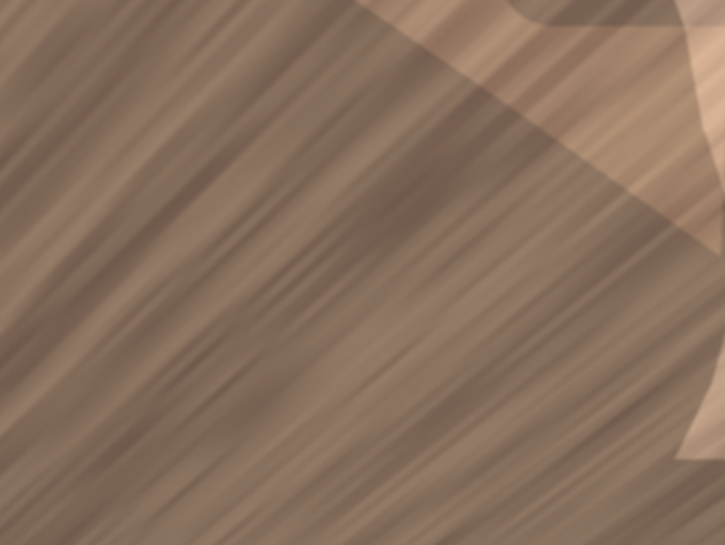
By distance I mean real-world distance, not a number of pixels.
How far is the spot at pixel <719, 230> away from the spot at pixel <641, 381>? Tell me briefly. approx 16 mm
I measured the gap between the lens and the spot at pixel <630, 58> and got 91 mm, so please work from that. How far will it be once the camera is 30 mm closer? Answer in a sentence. That would be 61 mm.
